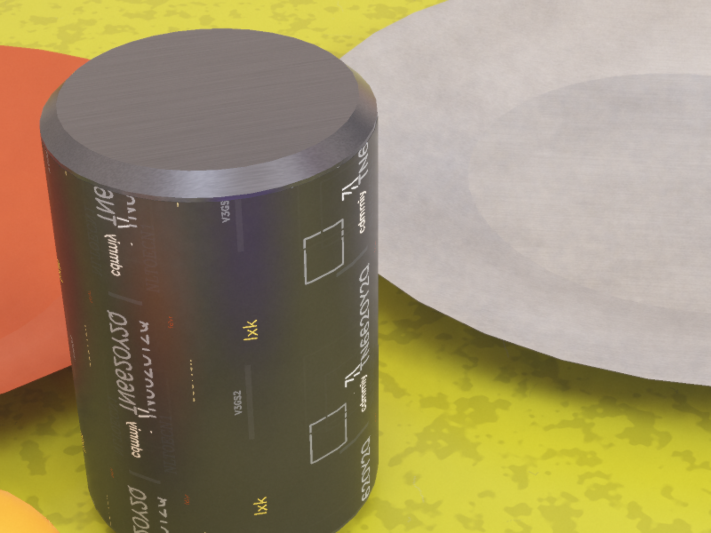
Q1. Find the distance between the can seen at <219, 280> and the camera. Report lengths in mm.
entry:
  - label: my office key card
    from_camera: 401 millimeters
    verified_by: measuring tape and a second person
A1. About 335 millimeters from the camera.

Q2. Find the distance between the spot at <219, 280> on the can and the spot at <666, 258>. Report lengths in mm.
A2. The distance is about 195 millimeters.

